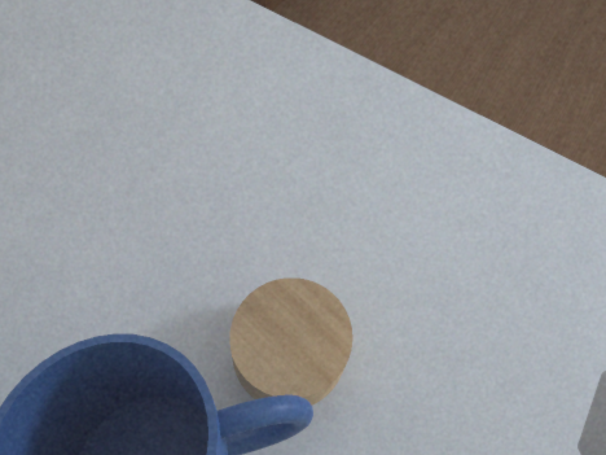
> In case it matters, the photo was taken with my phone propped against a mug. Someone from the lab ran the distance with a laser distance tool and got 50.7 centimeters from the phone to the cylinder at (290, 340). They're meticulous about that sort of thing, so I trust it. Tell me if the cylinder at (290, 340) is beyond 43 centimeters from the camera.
yes
